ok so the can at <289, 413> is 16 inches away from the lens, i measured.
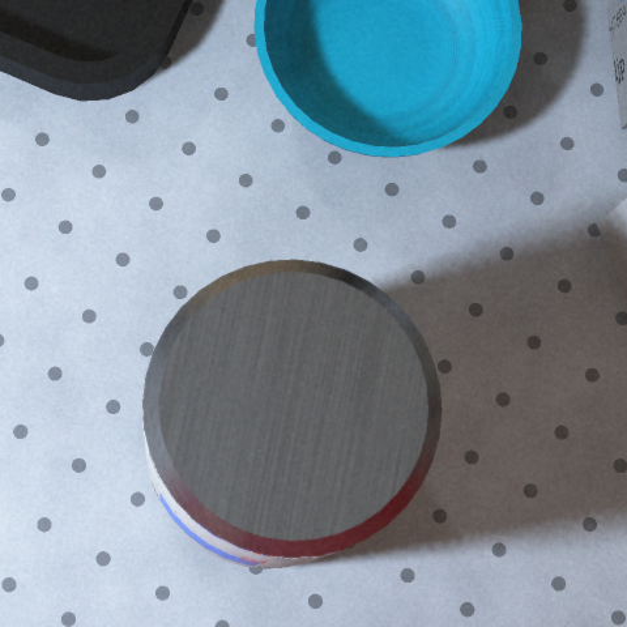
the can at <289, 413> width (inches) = 2.8
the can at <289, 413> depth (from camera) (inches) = 16
